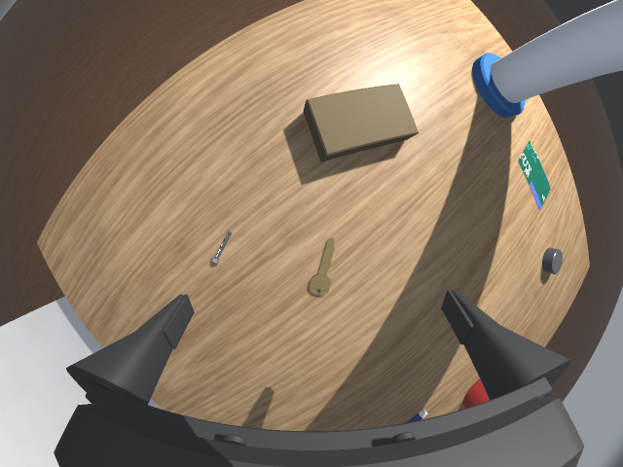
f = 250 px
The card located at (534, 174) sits 24.2 centimetres from the camera.
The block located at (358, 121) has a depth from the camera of 18 centimetres.
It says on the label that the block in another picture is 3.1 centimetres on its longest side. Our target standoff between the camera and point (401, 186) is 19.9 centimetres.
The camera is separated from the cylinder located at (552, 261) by 23.8 centimetres.
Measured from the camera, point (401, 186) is 21.7 centimetres away.
